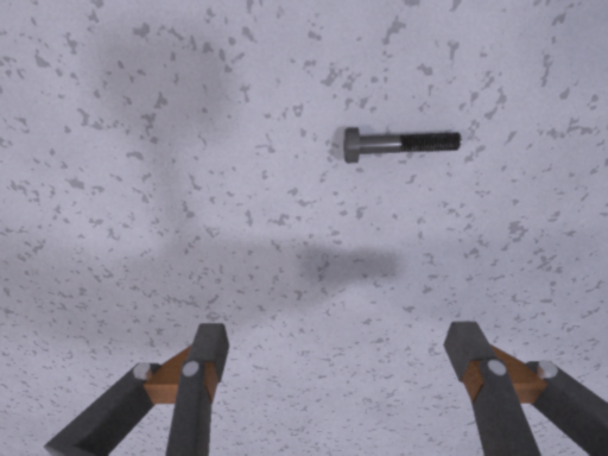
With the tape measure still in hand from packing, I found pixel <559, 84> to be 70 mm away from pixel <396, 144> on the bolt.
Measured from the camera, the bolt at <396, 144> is 129 mm away.
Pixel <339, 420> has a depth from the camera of 281 mm.
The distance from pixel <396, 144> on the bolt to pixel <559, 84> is 70 mm.
